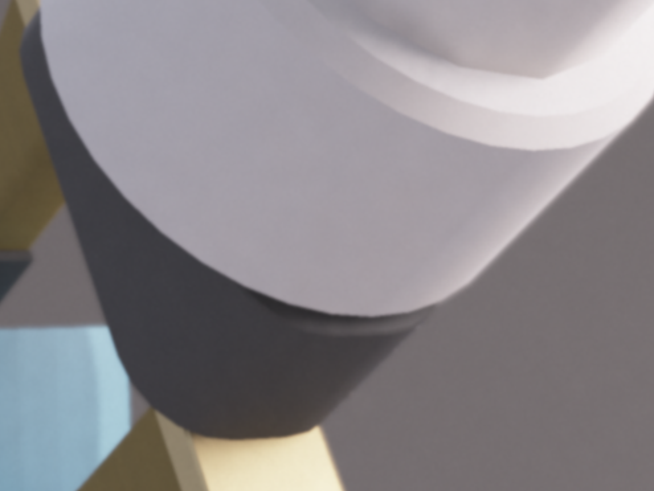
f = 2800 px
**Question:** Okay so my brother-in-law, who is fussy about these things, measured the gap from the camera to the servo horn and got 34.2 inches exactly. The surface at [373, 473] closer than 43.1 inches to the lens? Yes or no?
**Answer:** yes

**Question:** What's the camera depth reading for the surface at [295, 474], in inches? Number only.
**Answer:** 15.5

